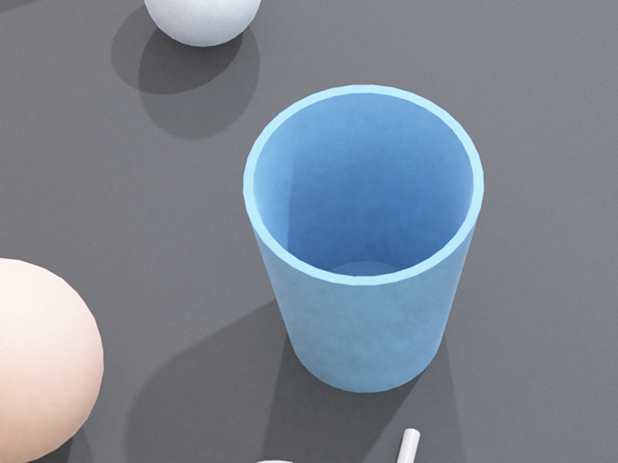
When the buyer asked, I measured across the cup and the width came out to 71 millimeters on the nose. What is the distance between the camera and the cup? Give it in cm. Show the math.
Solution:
Physical size = 7.1 cm (given)
Edges: (245, 202), (462, 266)
Size in pixels = sqrt((462 - 245)**2 + (266 - 202)**2) = 226 px
Focal length ~ 2530 px
Distance from the camera = focal length * physical size / size in pixels = 2530 * 7.1 / 226 = 79.5 cm
